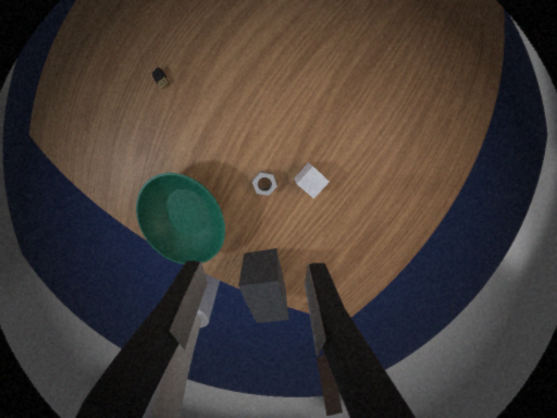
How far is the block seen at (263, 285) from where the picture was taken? Approx. 20.7 cm
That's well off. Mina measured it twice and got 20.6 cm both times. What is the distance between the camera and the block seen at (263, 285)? 20.6 cm
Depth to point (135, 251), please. Approx. 107.1 cm
